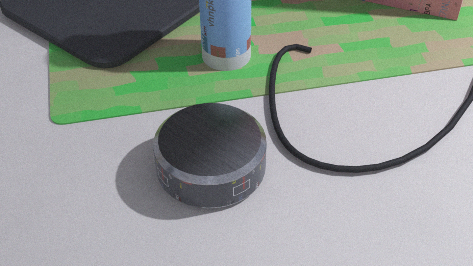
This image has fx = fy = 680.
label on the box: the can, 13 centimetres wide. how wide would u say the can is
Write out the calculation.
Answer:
True size ≈ 13.0 cm (from the question)
No estimate is needed, so the answer is 13.0 cm.
